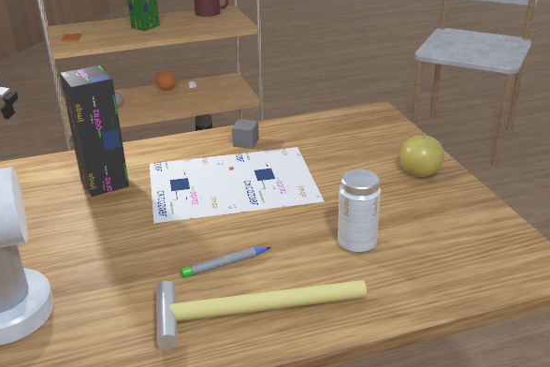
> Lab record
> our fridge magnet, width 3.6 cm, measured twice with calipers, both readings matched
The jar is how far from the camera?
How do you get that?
Actual span ≈ 5.9 cm
Opposite edges: (339, 209), (378, 212)
Apparent span = sqrt((378 - 339)^2 + (212 - 209)^2) = 39 px
Focal length ≈ 660 px
Distance = focal length * actual span / apparent span = 660 * 5.9 / 39 = 99.8 cm
